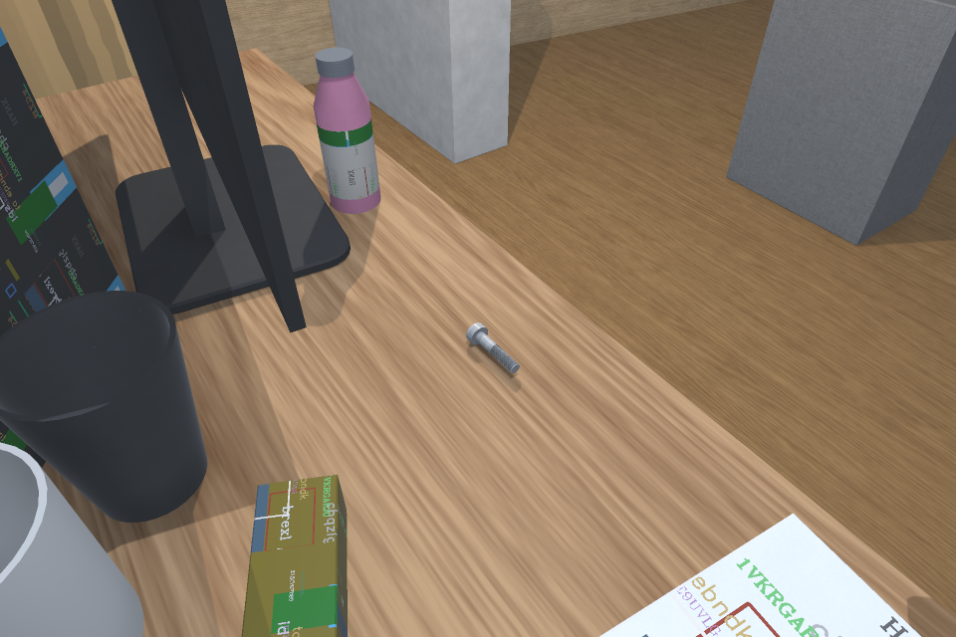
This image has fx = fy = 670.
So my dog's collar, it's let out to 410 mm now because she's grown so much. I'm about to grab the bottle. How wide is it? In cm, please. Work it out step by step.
Depth ≈ 56.5 cm
Opposite edges: (318, 134), (371, 127)
Size in the image = √((371 - 318)² + (134 - 127)²) = 53 px
Actual size = depth · size in the image / focal length = 56.5 · 53 / 670 = 4.5 cm
